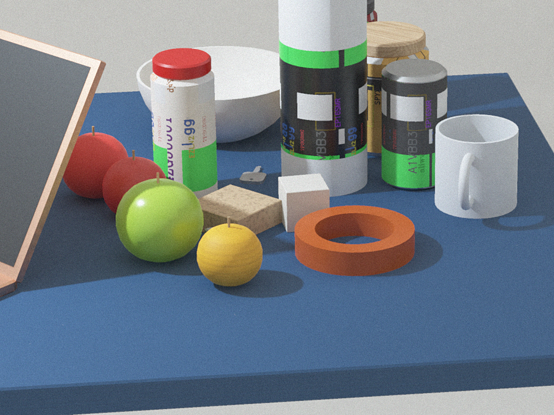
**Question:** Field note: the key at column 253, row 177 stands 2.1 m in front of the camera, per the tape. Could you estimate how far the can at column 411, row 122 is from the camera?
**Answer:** about 2.04 m

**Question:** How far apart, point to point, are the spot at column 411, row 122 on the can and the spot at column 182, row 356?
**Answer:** about 0.38 m

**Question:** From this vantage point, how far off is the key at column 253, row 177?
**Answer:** 2.1 m

